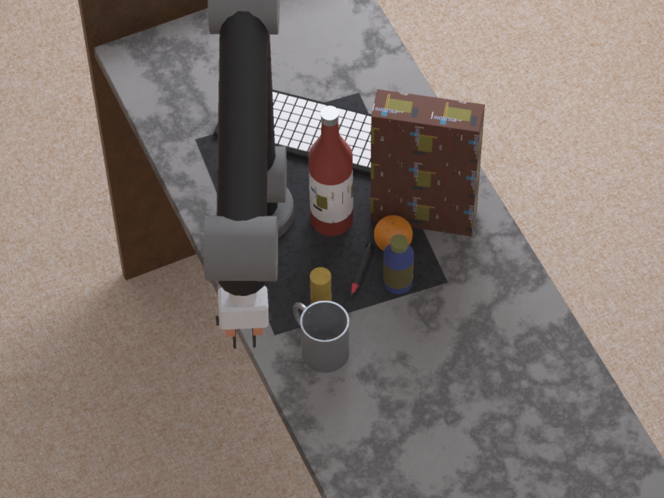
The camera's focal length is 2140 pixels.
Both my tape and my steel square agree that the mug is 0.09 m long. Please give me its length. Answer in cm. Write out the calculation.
Actual size ≈ 9.0 cm (as stated)
There's nothing to calculate: the length is 9.0 cm.
